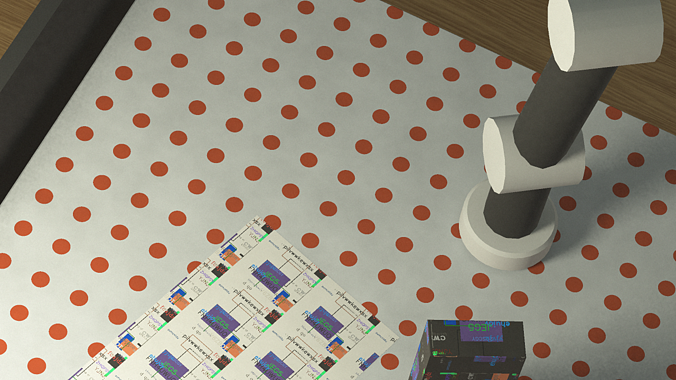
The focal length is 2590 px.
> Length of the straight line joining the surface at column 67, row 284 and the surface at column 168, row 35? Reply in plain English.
Measured point to point, the surface at column 67, row 284 and the surface at column 168, row 35 are 1.1 ft apart.
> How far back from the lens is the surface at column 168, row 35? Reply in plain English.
The distance from the camera to the surface at column 168, row 35 is 9.6 ft.
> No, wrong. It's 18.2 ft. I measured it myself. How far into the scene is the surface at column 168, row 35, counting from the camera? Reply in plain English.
The surface at column 168, row 35 sits 18.2 ft from the camera.
